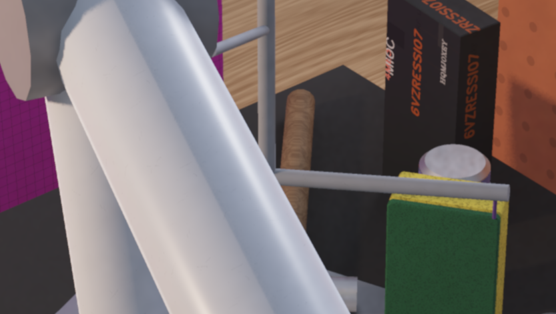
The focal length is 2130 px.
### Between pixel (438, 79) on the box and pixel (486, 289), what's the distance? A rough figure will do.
33 centimeters.

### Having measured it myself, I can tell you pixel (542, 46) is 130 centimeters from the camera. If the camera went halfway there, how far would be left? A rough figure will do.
65 centimeters.

